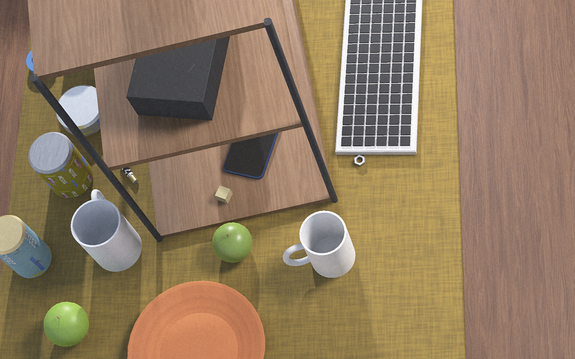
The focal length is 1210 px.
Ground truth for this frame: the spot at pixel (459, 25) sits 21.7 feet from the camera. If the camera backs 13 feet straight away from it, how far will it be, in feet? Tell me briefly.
That would be 34.7 feet.
